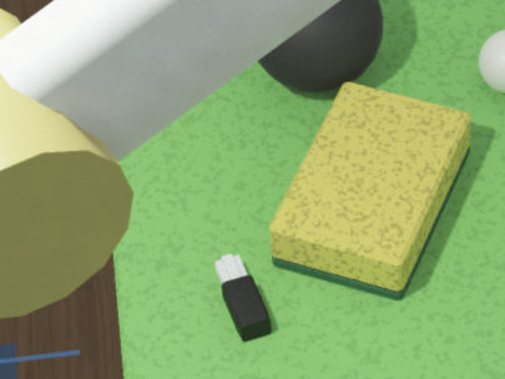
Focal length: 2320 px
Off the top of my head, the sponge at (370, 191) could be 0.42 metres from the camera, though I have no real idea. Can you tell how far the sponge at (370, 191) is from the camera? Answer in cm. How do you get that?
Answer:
Real size: about 6.9 cm
Endpoints: (304, 158), (438, 220)
Size in pixels = sqrt((438 - 304)^2 + (220 - 158)^2) = 148 px
Distance from the camera = focal length * real size / size in pixels = 2320 * 6.9 / 148 = 108.2 cm
